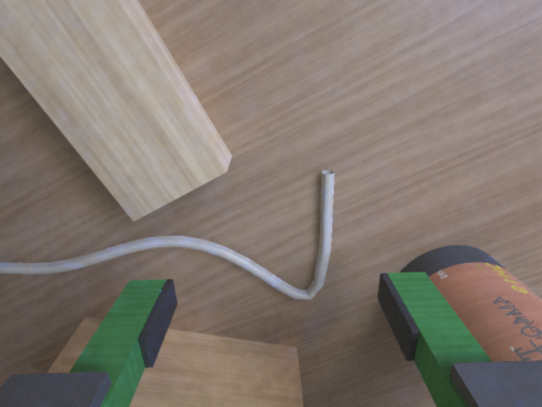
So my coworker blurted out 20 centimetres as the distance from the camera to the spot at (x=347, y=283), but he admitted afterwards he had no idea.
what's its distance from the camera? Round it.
17 centimetres
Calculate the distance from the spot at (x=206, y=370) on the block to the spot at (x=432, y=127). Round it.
15 centimetres
